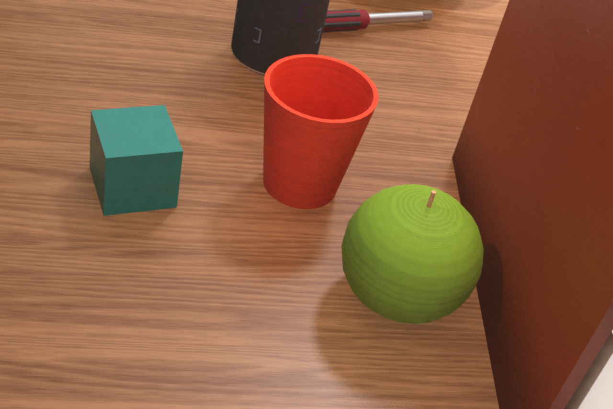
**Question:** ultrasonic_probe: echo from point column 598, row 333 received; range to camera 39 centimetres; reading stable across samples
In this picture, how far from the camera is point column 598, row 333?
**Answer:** 39 centimetres

